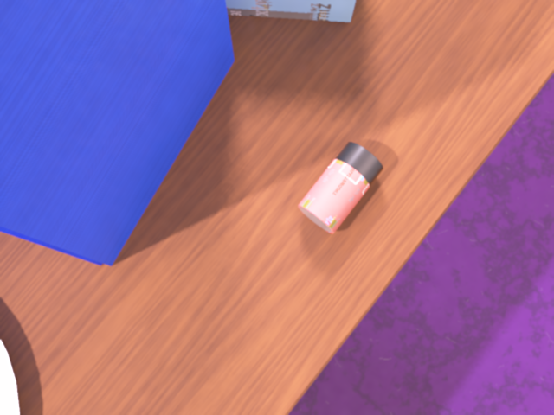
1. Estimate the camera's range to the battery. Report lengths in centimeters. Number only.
52.4
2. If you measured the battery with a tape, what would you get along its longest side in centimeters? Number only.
6.4
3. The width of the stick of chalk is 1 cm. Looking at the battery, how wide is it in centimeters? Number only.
3.2
